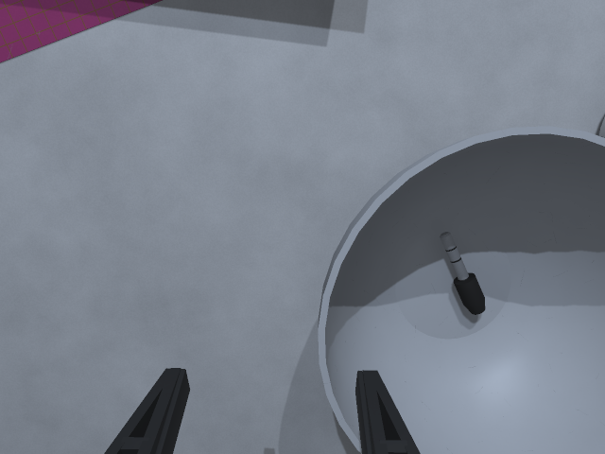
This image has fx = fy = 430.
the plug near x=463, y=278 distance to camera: 24.4 cm
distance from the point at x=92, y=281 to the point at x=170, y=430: 15.7 cm
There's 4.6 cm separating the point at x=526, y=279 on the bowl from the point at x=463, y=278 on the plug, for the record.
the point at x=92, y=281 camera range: 26.4 cm
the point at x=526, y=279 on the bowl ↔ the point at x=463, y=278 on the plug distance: 4.6 cm
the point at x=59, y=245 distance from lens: 25.9 cm
